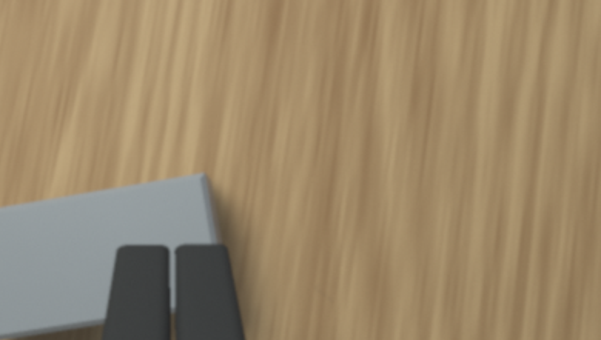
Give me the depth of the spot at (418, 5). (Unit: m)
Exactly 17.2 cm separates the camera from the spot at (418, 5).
0.172 metres

